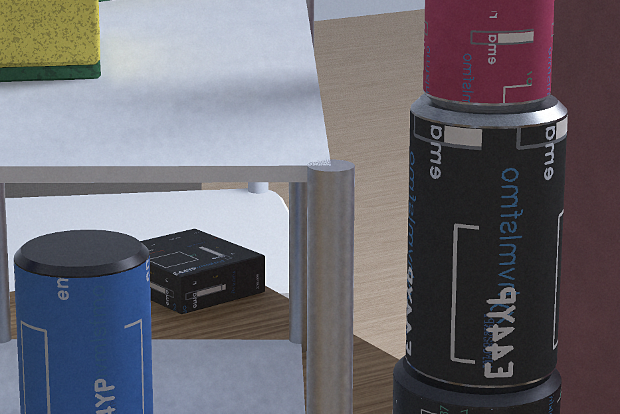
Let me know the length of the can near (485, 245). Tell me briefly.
It comes to about 12.1 centimetres.
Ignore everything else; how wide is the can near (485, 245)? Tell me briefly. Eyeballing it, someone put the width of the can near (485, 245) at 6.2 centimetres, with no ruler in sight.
6.5 centimetres or so.
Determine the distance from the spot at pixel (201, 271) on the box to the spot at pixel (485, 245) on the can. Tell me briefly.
Around 45.7 centimetres, point to point.
